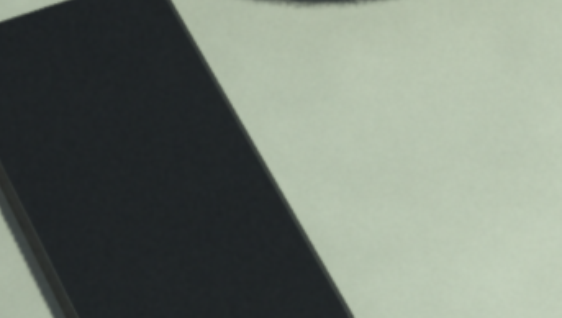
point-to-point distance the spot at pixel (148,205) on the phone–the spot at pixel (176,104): 4 cm.
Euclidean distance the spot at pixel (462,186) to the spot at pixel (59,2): 14 cm.
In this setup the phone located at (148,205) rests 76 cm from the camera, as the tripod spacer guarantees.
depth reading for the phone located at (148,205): 76 cm.
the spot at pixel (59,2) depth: 81 cm.
